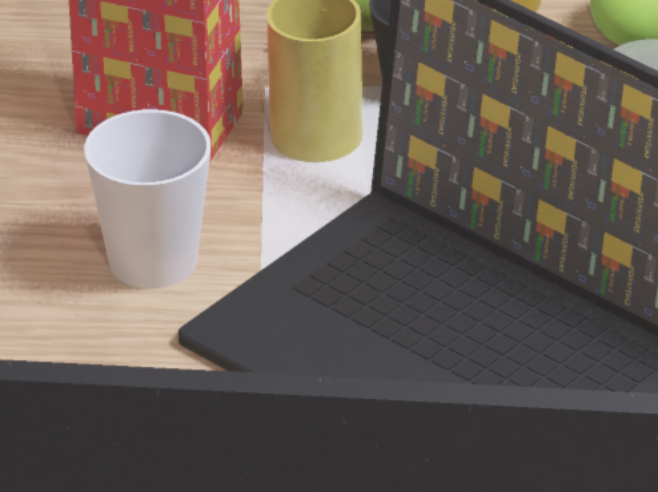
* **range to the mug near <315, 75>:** 4.4 m
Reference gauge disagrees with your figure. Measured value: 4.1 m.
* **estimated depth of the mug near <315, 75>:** 4.1 m
